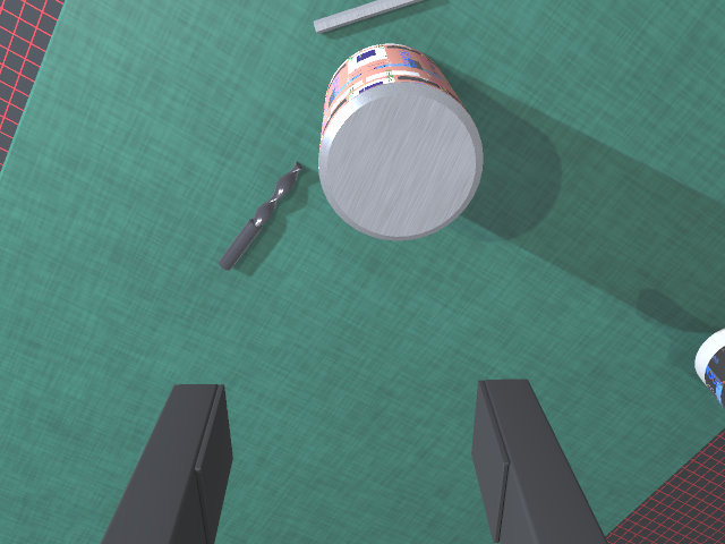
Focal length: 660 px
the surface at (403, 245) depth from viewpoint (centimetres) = 43
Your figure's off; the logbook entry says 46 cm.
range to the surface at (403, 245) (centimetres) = 46
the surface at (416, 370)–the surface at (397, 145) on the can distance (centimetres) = 24.7
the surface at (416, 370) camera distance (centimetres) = 51.1
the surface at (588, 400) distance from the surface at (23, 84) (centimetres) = 100.8
